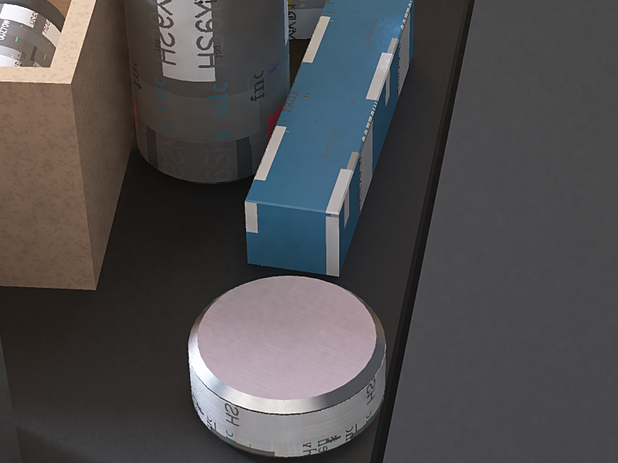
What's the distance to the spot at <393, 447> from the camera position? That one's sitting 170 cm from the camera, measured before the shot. 170 cm
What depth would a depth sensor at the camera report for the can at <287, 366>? ~76.2 cm
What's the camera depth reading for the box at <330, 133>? ~87.5 cm
